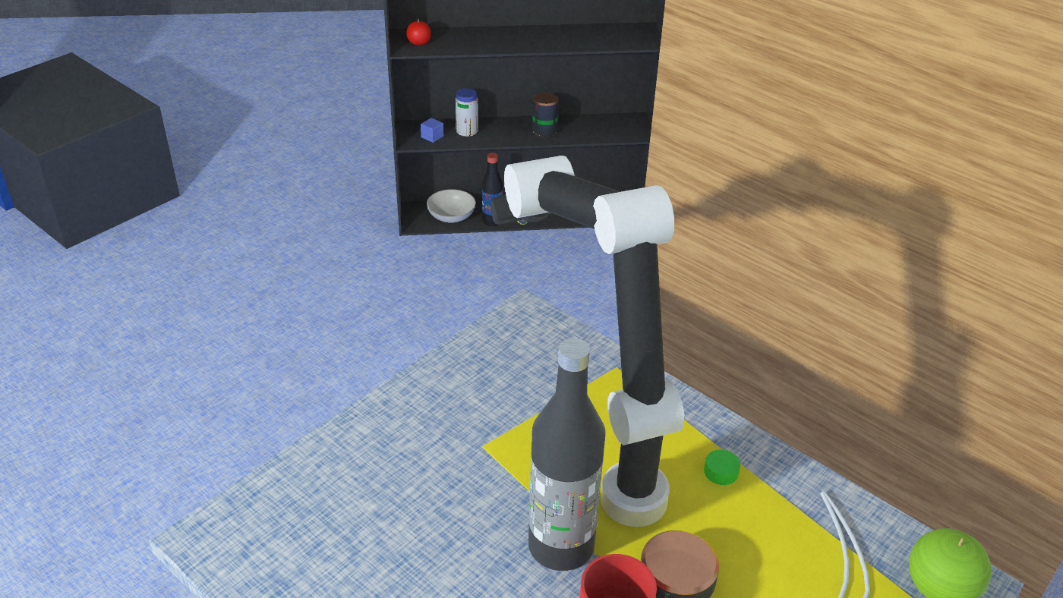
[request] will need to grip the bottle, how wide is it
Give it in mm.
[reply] 74 mm
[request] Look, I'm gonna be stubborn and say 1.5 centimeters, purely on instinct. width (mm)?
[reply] 74 mm
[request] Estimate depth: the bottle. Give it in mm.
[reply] 1080 mm
